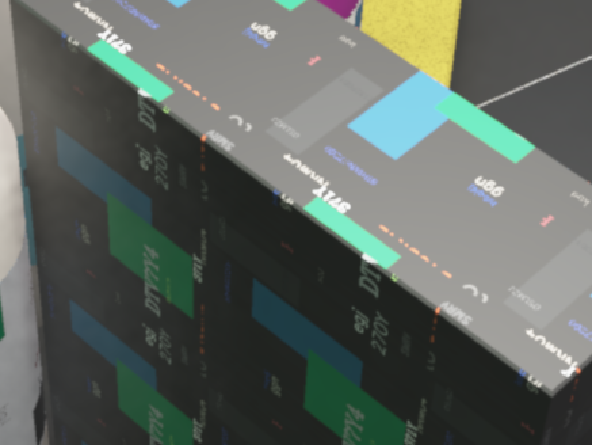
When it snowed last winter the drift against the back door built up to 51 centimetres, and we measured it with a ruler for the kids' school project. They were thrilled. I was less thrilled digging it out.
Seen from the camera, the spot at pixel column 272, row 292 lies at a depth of 50.1 centimetres.
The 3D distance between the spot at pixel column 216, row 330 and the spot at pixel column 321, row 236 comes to 8 centimetres.
